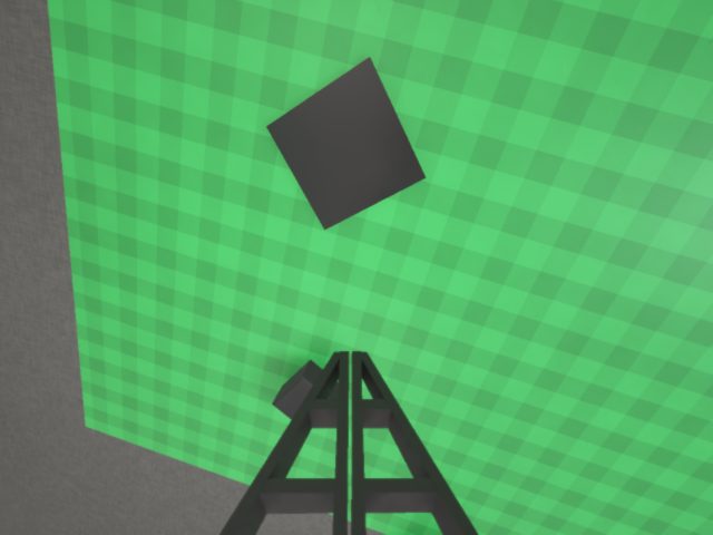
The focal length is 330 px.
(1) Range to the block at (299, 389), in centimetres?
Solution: 22 centimetres
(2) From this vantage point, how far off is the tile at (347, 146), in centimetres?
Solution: 18 centimetres
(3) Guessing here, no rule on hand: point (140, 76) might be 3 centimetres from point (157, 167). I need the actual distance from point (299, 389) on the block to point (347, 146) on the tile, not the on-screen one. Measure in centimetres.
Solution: 16 centimetres
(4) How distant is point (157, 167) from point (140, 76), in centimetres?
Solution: 5 centimetres
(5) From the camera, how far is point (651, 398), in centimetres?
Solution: 20 centimetres
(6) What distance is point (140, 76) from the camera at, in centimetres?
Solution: 19 centimetres
